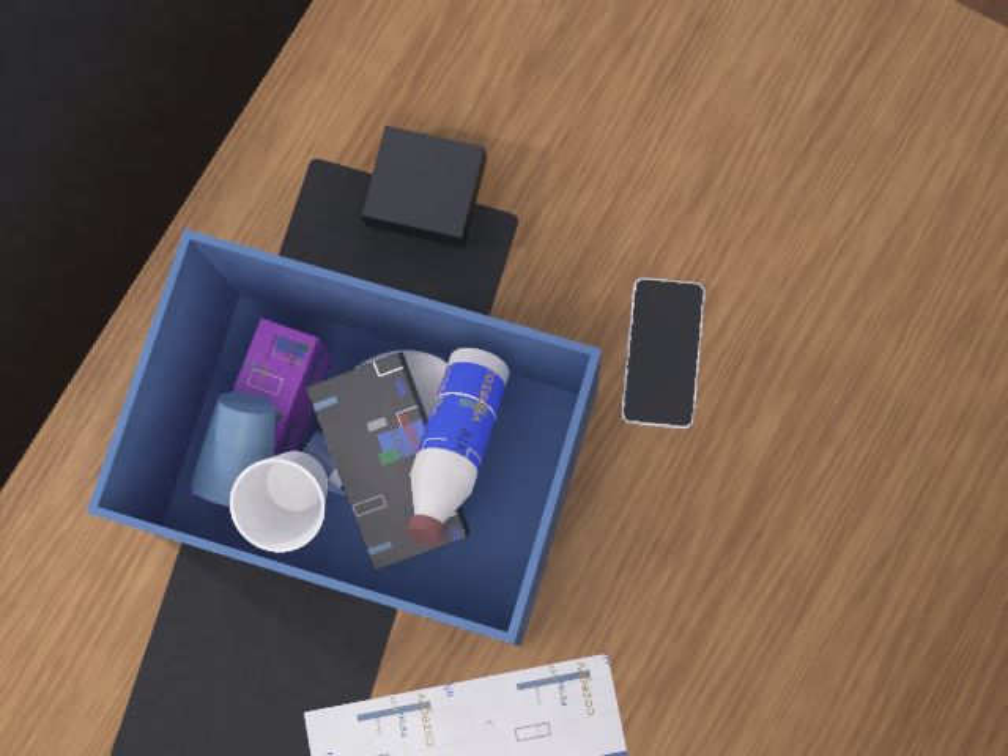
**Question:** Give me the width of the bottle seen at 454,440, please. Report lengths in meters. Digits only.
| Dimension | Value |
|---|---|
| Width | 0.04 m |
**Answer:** 0.04

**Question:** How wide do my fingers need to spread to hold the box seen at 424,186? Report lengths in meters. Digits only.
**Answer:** 0.08

